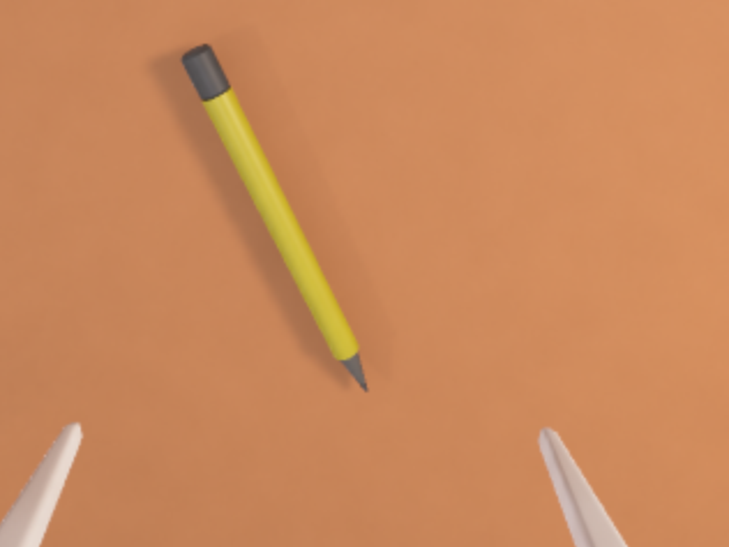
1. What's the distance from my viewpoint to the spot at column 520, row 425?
Its depth is about 310 mm.
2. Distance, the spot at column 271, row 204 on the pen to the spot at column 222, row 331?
Looks like 68 mm.
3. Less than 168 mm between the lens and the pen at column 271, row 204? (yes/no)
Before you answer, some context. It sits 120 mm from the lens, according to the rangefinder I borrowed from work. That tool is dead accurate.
yes
